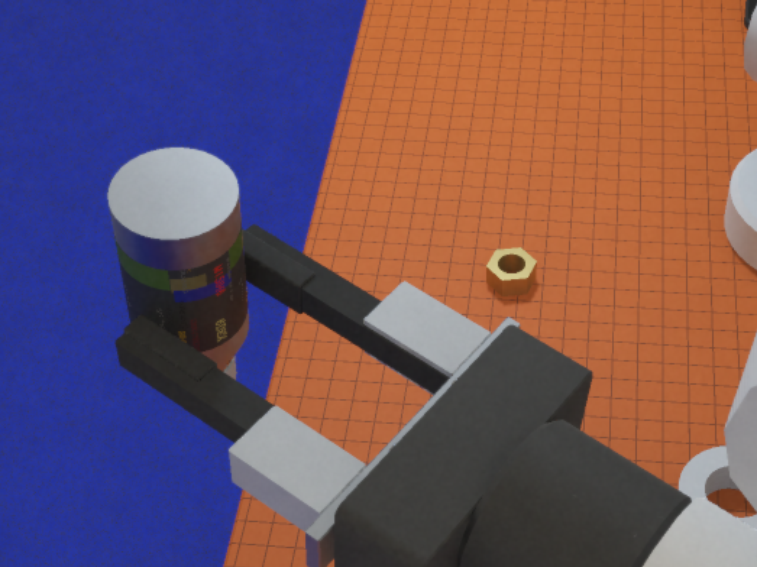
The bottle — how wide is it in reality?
0.041 m

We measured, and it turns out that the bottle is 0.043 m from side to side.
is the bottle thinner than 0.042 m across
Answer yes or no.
No

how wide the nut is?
0.029 m

